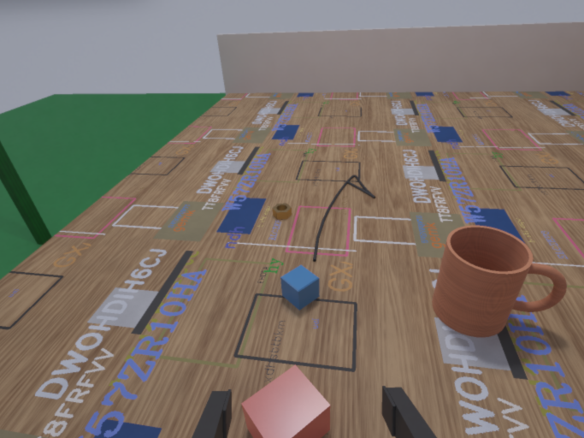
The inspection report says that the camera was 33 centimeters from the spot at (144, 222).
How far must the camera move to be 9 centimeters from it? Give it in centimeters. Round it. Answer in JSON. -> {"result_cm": 24}
